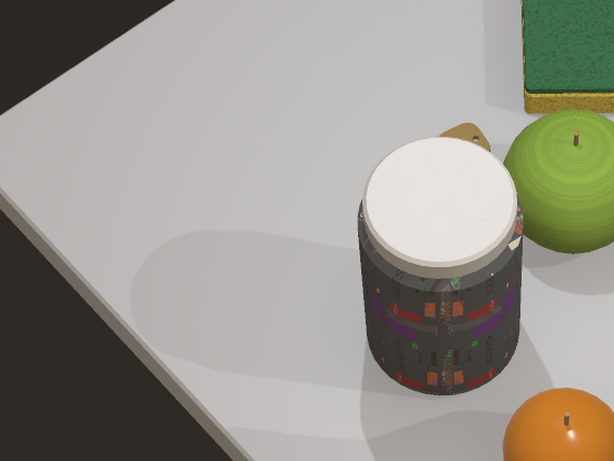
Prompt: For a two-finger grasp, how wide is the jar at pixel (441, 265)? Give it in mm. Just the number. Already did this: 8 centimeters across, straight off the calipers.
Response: 80

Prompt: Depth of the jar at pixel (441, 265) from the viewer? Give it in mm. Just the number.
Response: 1109

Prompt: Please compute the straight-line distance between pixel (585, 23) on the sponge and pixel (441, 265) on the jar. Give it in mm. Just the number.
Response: 264

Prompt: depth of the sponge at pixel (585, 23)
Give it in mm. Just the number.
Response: 1316

